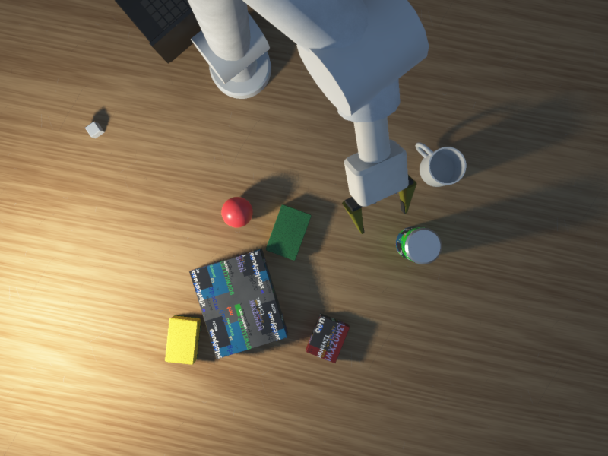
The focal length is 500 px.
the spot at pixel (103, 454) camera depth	1113mm
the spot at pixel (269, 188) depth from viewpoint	1099mm
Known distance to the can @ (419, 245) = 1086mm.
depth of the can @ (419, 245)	1086mm
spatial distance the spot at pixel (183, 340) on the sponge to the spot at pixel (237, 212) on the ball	331mm
